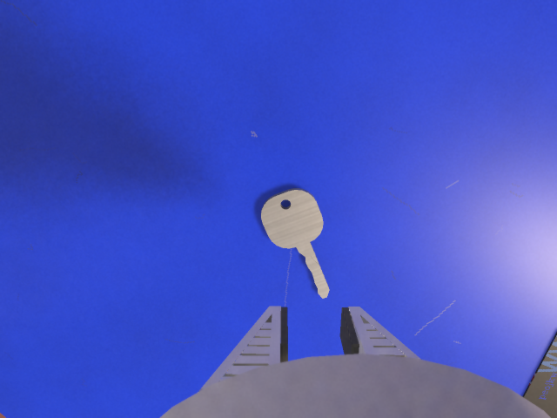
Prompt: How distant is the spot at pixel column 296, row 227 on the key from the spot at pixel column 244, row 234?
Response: 21 millimeters

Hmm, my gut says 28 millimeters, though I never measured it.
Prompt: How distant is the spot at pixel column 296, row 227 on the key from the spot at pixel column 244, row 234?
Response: 21 millimeters

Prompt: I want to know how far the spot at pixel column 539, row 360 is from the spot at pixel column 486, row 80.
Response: 127 millimeters

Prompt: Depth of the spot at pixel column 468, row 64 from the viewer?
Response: 119 millimeters

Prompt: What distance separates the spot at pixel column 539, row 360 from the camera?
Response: 157 millimeters

